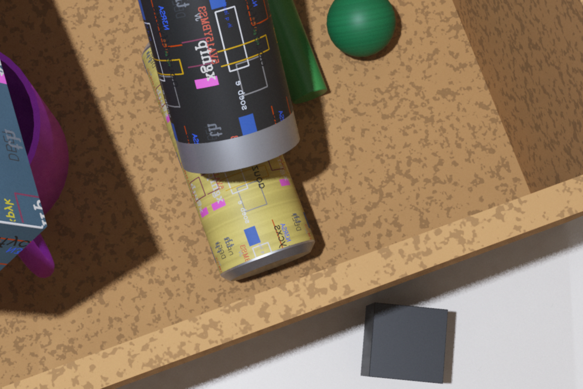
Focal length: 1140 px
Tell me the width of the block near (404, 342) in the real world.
I'd put it at 1.7 inches.

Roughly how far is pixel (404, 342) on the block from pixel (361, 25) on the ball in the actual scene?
Around 6.7 inches, point to point.

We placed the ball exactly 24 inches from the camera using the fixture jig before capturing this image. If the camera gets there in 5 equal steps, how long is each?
That would be 4.8 inches.

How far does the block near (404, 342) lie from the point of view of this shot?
Depth: 23.1 inches.

